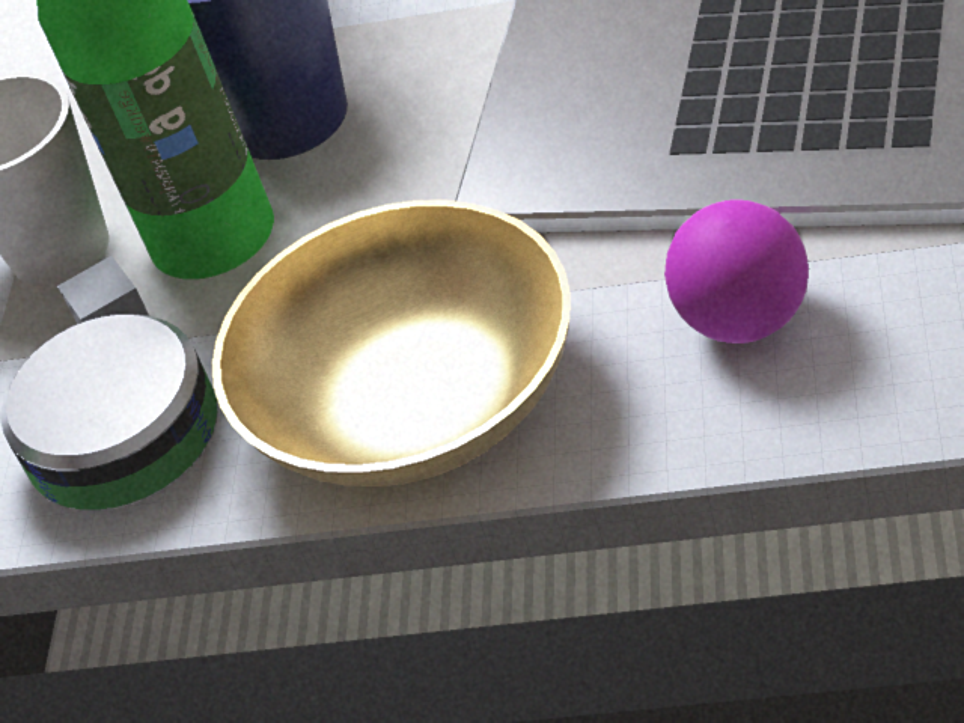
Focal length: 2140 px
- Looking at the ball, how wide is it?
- 2.2 inches
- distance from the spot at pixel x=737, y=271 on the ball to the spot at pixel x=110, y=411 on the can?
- 10.1 inches
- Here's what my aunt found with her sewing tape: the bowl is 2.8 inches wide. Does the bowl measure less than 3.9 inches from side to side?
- yes
